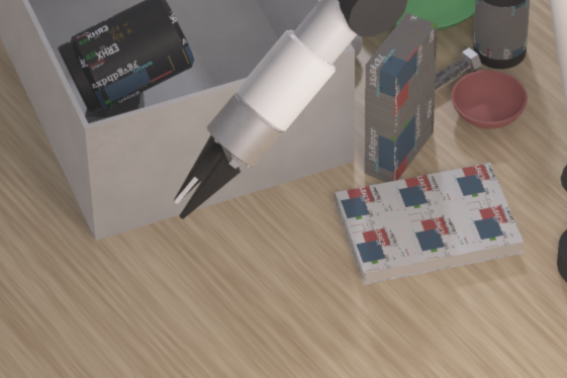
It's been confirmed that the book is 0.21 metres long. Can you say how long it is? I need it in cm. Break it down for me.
Actual size = 21.0 cm, as given
No estimate is needed, so the answer is 21.0 cm.
